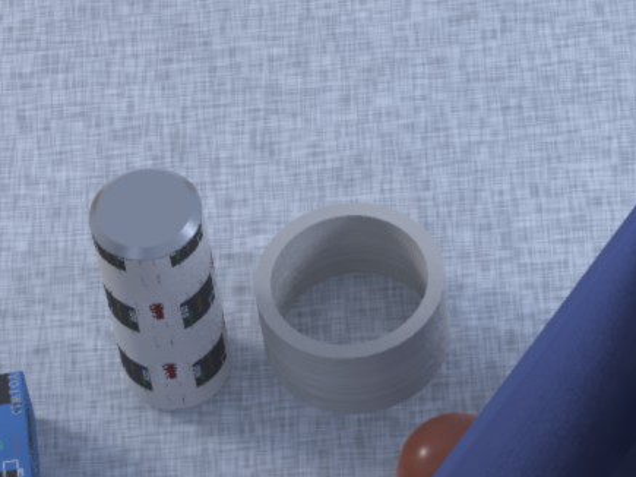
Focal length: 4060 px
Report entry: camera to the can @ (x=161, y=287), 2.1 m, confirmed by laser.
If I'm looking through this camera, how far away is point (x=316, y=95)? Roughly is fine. That's 2.3 m.
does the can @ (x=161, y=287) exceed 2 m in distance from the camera yes
